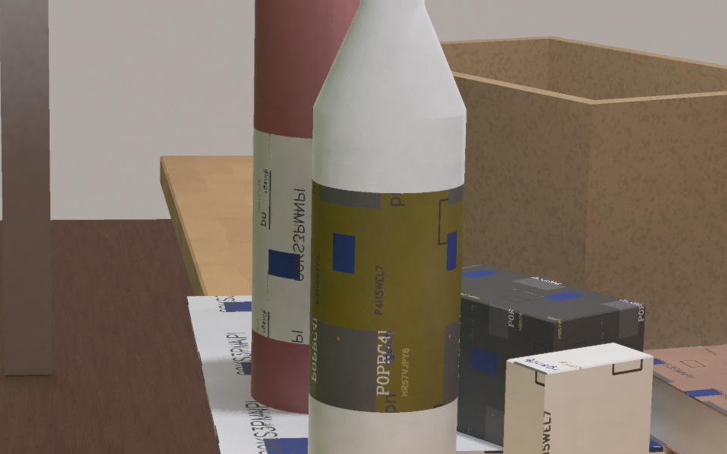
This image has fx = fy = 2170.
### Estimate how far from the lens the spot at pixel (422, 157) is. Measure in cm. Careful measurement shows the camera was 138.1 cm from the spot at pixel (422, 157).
138.1 cm

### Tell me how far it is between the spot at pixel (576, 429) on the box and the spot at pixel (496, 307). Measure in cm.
roughly 15 cm

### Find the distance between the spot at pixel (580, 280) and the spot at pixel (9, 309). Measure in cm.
roughly 403.6 cm

